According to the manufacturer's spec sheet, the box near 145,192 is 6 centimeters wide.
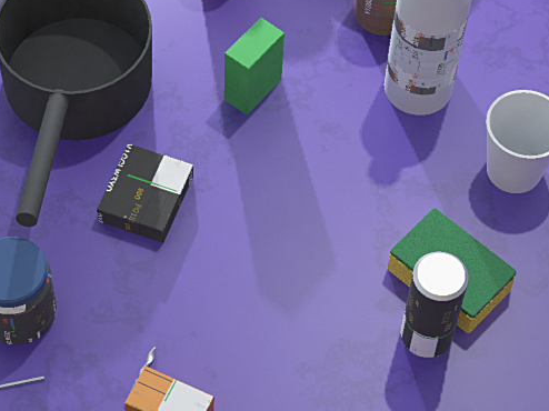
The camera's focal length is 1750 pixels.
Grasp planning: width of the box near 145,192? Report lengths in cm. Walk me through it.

True span = 6.0 cm (given)
Answer: 6.0 cm
